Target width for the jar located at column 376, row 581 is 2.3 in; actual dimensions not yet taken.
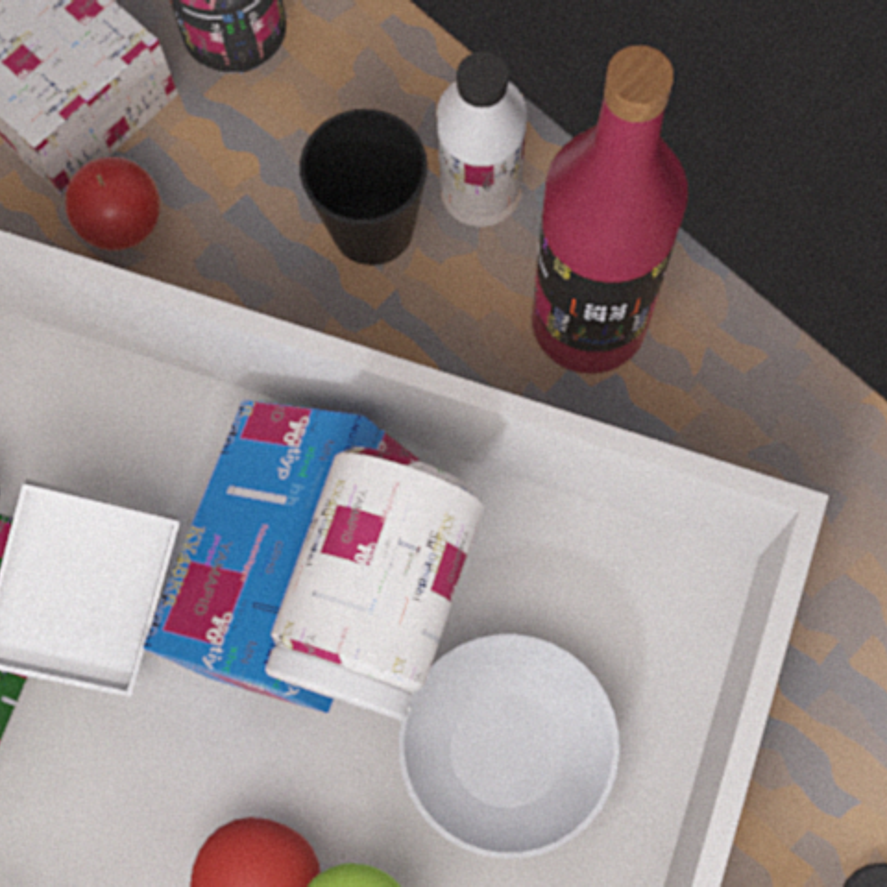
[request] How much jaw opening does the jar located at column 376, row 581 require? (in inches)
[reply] 3.2
